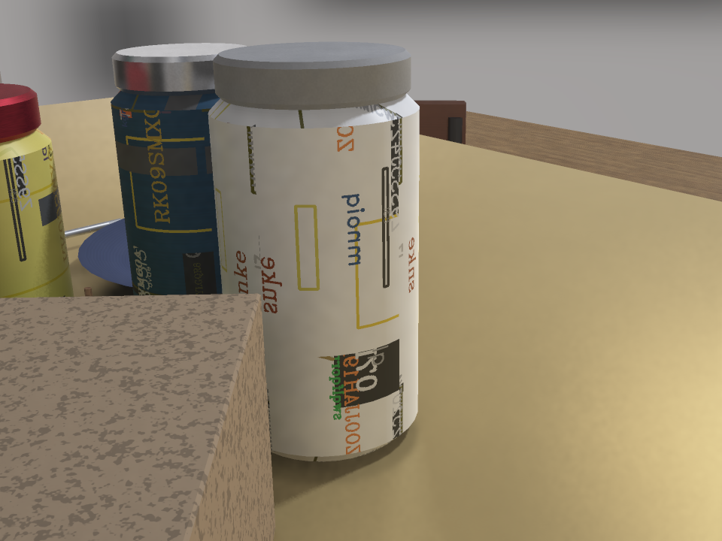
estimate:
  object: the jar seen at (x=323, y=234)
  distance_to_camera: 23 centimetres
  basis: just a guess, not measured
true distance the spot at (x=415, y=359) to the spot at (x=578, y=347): 12 centimetres.
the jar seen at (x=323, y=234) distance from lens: 28 centimetres.
